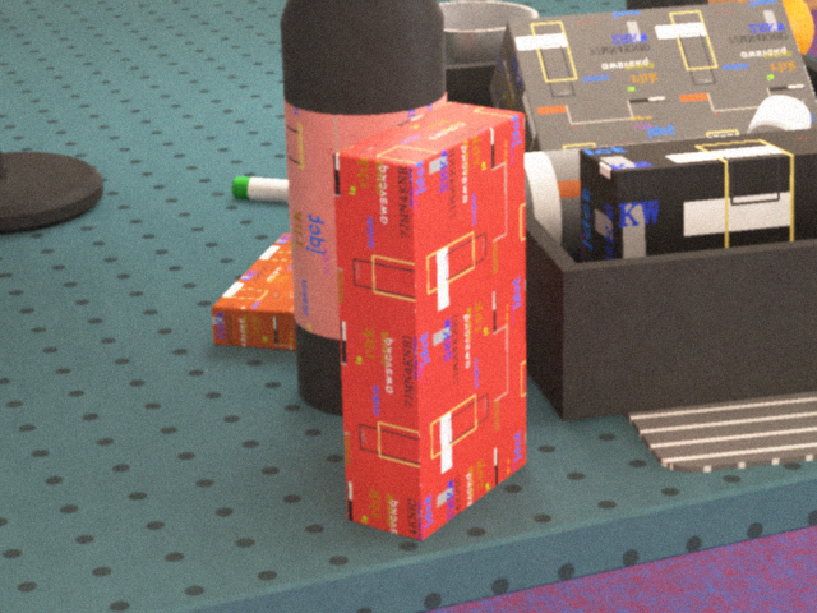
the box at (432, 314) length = 7 inches
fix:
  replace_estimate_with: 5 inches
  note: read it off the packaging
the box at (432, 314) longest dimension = 5 inches
